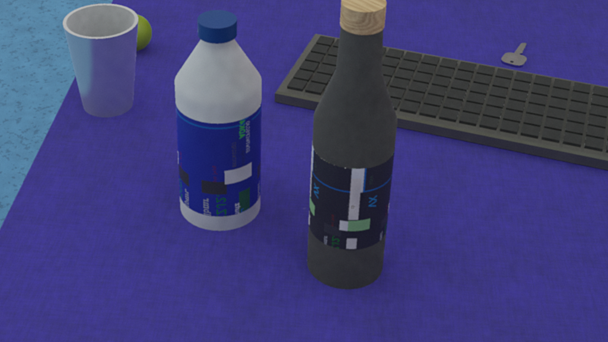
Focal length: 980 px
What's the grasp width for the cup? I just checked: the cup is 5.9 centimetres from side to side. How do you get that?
Physical size: about 5.9 cm (from the question)
There's nothing to calculate: the width is 5.9 cm.
